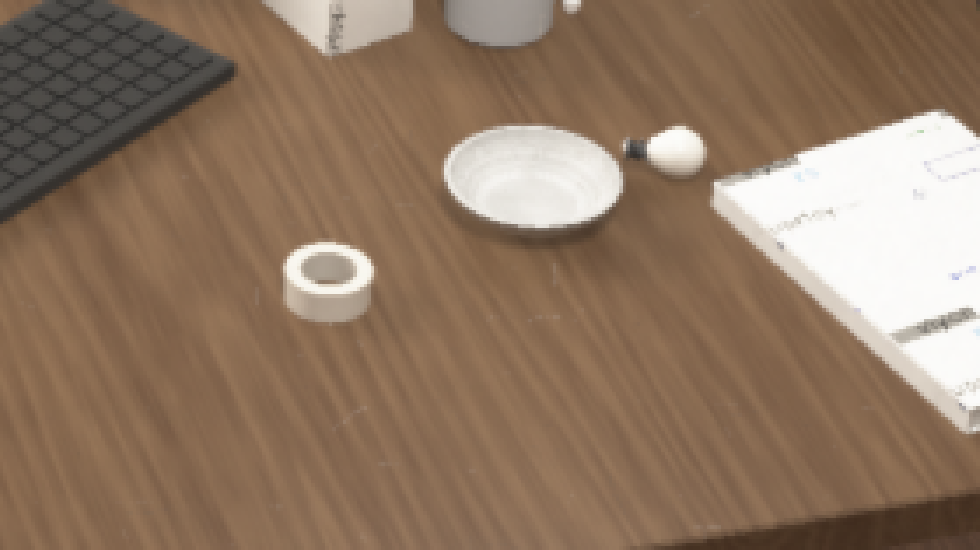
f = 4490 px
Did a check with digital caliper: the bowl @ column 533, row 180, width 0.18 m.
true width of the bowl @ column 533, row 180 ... 0.18 m
